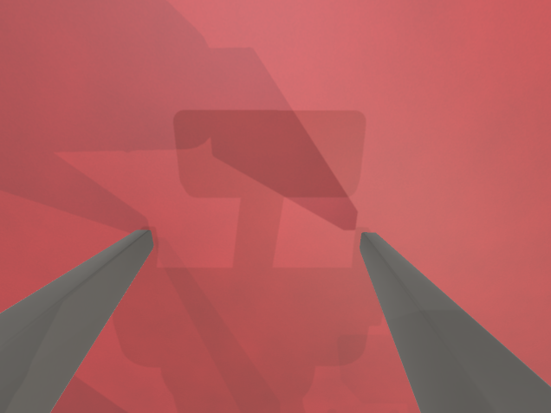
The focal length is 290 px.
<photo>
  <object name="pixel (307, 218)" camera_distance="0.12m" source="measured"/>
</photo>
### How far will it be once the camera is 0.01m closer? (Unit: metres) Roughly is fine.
0.11m

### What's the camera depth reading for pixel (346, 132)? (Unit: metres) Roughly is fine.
About 0.11m

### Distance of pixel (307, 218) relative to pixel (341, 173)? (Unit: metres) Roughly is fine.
About 0.02m

